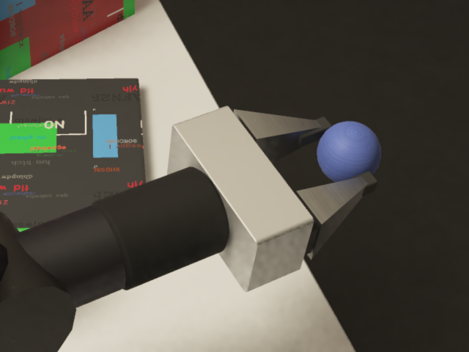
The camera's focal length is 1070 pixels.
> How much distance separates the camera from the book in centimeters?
91 cm
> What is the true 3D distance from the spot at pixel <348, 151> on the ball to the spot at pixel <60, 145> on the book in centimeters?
33.1 cm
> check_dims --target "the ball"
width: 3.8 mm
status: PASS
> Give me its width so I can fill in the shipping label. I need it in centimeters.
That 3.8 mm doesn't fit this picture. I'd estimate 3.8 cm.
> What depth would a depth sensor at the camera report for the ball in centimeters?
65.2 cm
